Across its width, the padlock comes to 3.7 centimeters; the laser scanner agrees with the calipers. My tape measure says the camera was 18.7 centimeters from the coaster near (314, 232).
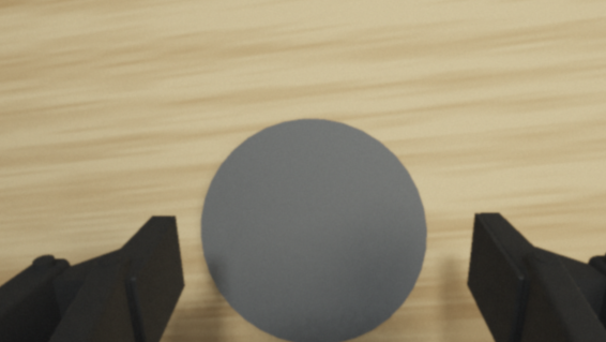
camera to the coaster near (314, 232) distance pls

18.7 centimeters

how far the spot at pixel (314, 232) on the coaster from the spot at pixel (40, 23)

roughly 14.5 centimeters

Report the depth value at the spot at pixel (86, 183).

roughly 20.4 centimeters

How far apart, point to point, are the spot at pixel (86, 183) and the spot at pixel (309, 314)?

roughly 10.9 centimeters

